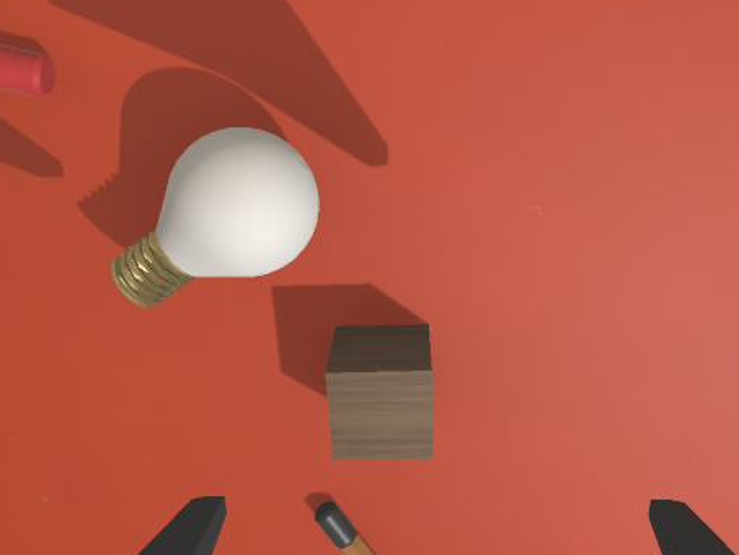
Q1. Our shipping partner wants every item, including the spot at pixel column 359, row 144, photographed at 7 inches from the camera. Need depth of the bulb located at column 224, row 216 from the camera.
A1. 5.3 inches

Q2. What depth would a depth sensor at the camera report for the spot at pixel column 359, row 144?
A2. 6.2 inches

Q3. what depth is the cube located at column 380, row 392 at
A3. 6.1 inches

